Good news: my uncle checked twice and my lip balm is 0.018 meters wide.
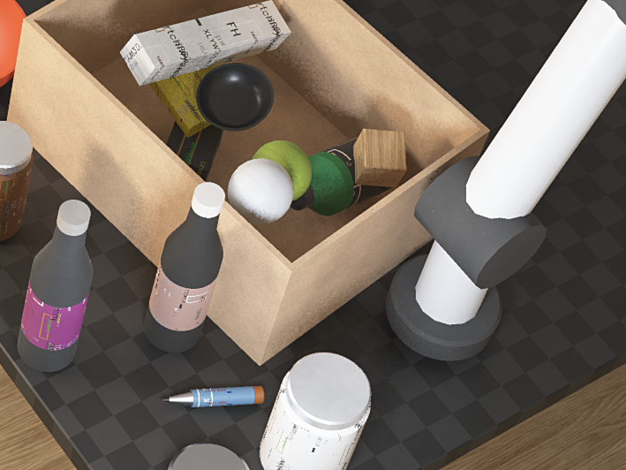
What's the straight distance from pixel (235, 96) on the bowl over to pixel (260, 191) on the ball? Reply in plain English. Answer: Taking depth into account, pixel (235, 96) on the bowl and pixel (260, 191) on the ball are 0.2 meters apart.
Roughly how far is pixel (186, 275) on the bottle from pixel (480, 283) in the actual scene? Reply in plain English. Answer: The 3D distance between pixel (186, 275) on the bottle and pixel (480, 283) comes to 0.3 meters.
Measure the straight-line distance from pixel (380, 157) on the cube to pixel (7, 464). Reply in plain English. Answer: A string stretched from pixel (380, 157) on the cube to pixel (7, 464) would measure 1.05 meters.
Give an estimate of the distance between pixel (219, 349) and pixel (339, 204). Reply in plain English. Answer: A straight line from pixel (219, 349) to pixel (339, 204) would be 0.2 meters long.
